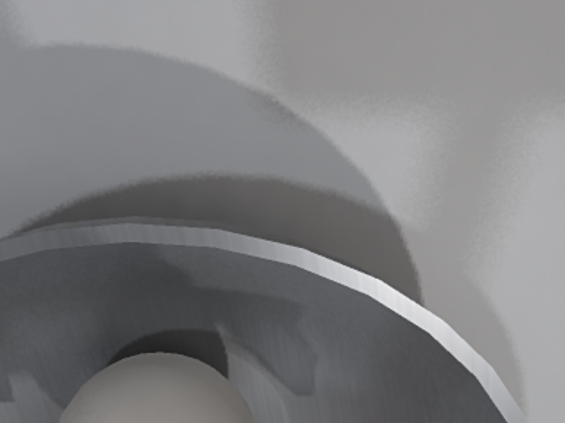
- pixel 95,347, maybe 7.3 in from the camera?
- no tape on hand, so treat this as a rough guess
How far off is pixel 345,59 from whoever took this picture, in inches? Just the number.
5
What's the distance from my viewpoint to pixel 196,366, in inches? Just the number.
5.1
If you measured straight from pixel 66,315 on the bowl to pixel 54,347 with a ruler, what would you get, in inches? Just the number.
0.4
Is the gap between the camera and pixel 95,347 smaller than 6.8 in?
yes
